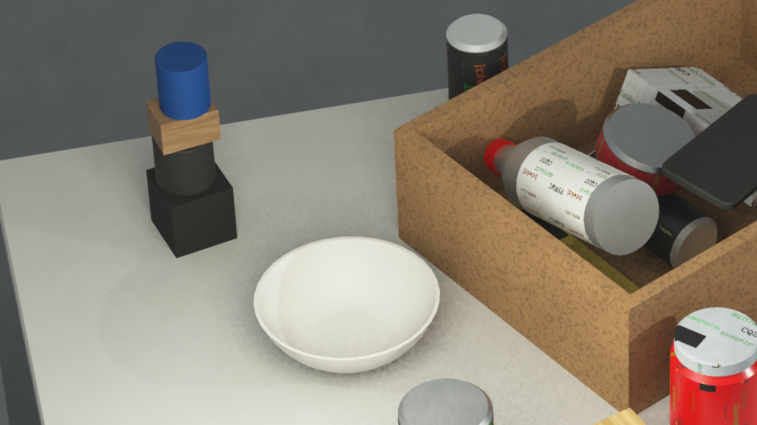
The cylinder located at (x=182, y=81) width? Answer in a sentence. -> The width of the cylinder located at (x=182, y=81) is 0.04 m.
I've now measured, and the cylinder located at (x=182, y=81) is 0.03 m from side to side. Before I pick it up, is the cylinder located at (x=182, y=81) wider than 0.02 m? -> yes
